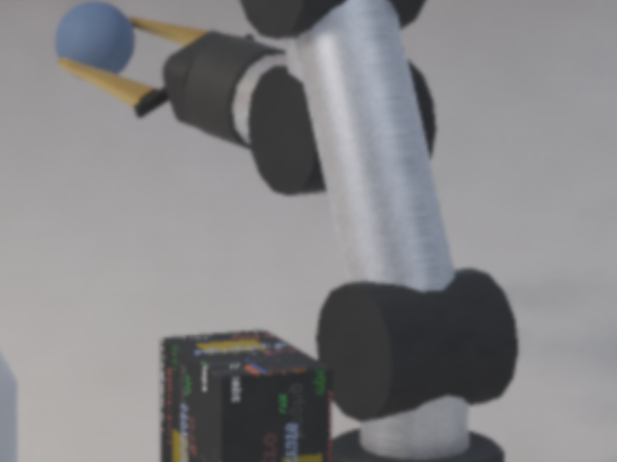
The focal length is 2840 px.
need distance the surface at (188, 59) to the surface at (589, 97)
approx. 5ft
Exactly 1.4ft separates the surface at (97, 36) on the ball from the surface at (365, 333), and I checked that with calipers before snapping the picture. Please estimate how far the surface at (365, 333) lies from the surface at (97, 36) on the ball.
1.4ft
